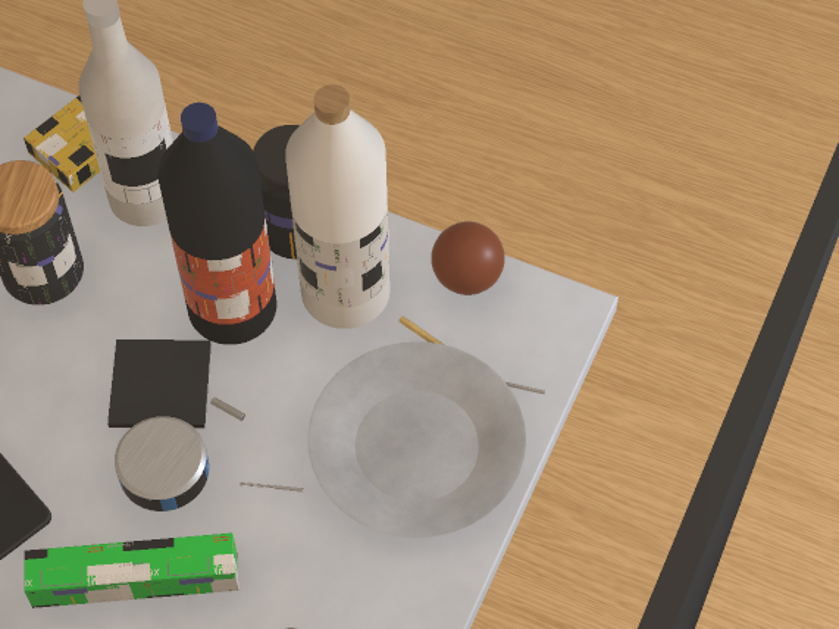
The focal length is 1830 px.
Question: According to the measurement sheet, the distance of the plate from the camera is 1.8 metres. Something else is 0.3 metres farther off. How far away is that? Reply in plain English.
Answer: It works out to 2.1 metres.

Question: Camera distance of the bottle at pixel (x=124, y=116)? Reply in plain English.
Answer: The z-distance from the camera to the bottle at pixel (x=124, y=116) is 1.77 metres.

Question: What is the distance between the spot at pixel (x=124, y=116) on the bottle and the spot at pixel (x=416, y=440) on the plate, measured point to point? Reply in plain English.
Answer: Straight-line distance, the spot at pixel (x=124, y=116) on the bottle to the spot at pixel (x=416, y=440) on the plate: 0.42 metres.

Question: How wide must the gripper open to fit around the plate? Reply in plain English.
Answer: Edge to edge, the plate spans 0.21 metres.

